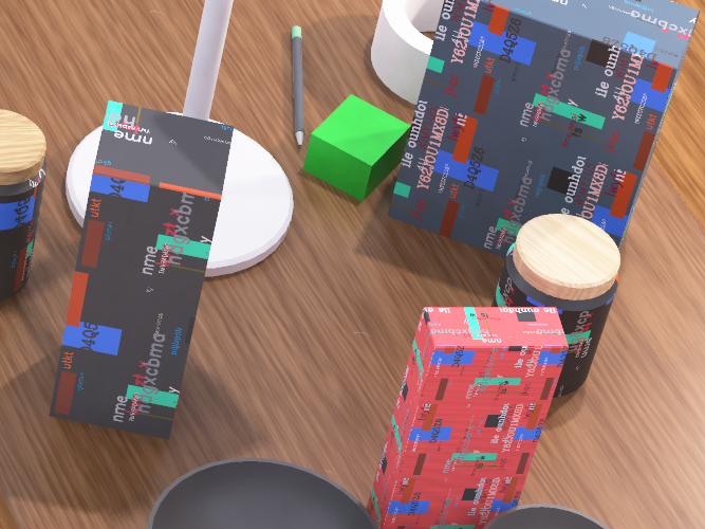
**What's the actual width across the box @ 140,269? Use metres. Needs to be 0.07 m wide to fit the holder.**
0.08

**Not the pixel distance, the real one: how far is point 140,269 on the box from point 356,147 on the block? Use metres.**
0.33

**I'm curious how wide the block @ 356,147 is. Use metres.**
0.06

